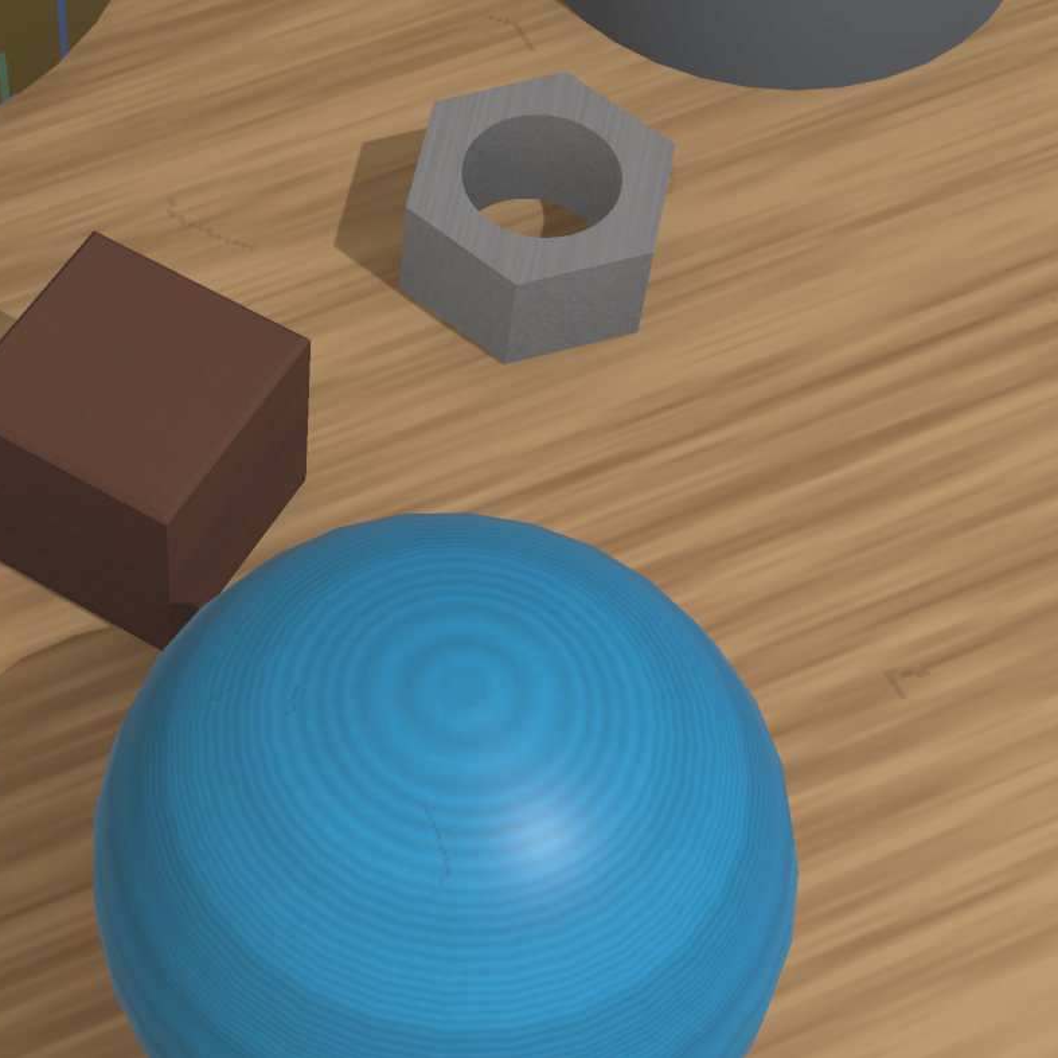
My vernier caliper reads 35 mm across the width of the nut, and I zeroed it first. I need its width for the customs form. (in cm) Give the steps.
Physical span ≈ 3.5 cm, as given
So the width is 3.5 cm.
